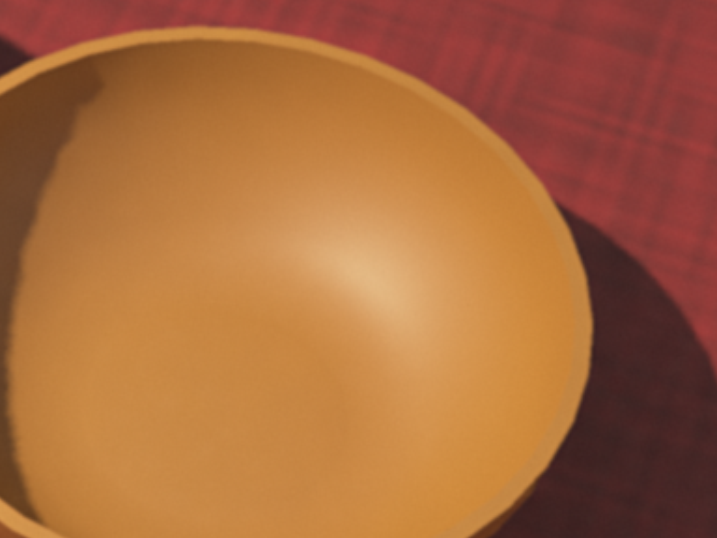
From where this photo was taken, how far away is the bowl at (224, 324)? Around 50.1 centimeters.
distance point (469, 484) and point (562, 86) Around 11.8 centimeters.
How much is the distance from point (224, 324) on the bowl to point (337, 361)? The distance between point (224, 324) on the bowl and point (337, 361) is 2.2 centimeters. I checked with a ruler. 2.2 centimeters.
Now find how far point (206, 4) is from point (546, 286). Around 11.8 centimeters.
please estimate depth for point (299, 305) Around 50.2 centimeters.
